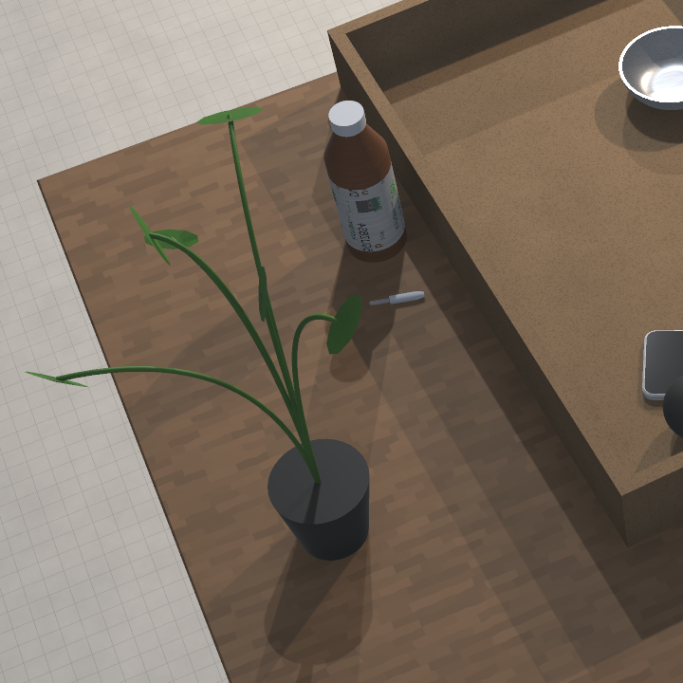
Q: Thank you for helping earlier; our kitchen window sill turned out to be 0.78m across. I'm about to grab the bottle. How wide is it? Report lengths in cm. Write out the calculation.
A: Depth ~ 182.7 cm
Edge pixels: (332, 188), (393, 173)
Size in the image = sqrt((393 - 332)**2 + (188 - 173)**2) = 63 px
Focal length ~ 2120 px
True size = depth * size in the image / focal length = 182.7 * 63 / 2120 = 5.4 cm
